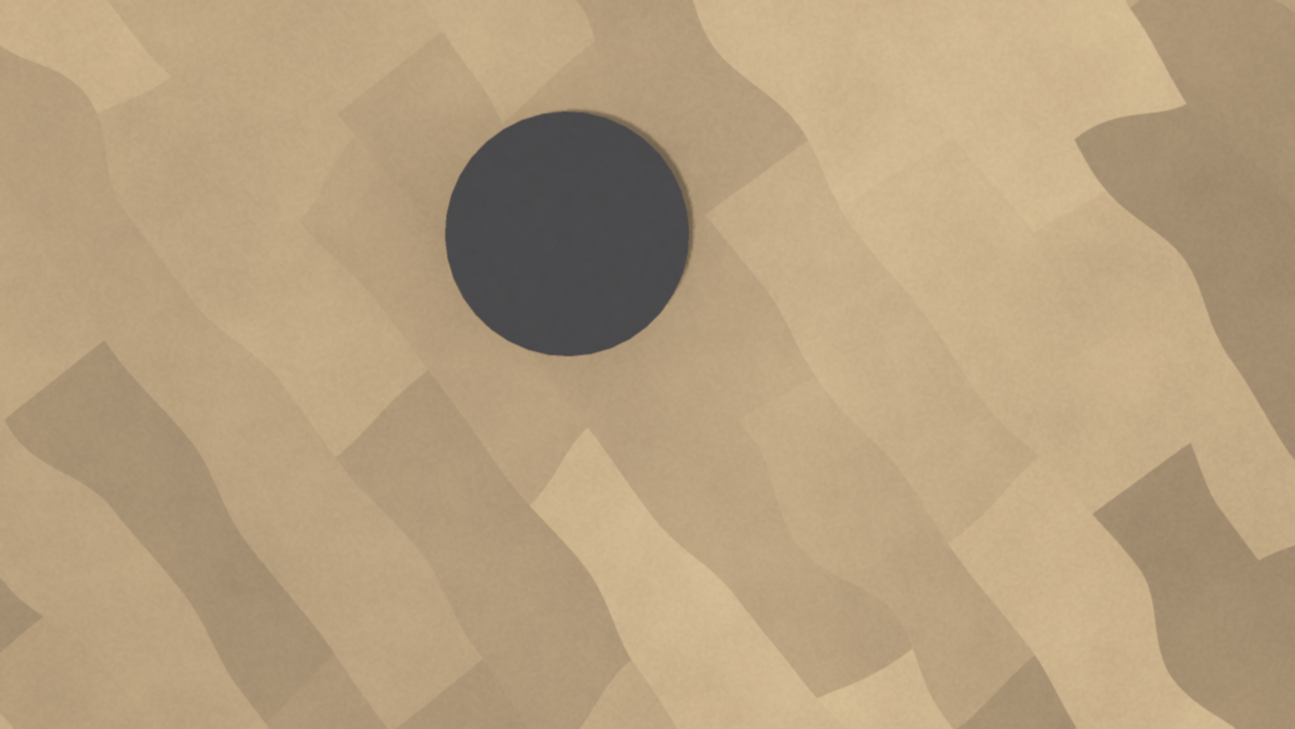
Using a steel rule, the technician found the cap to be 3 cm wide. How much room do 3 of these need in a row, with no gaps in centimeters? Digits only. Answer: 9
